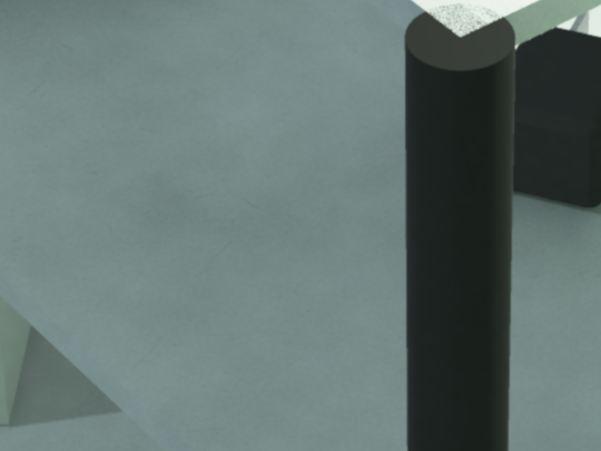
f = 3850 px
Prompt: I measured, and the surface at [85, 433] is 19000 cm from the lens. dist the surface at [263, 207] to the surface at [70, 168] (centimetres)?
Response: 4 cm.

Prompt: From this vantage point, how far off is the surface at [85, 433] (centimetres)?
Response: About 94 cm, going by the photo. Is 19000 cm a typo?

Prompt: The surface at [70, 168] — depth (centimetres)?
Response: 79 cm.

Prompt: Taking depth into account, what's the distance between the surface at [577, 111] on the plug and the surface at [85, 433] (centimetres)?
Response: 22 cm.

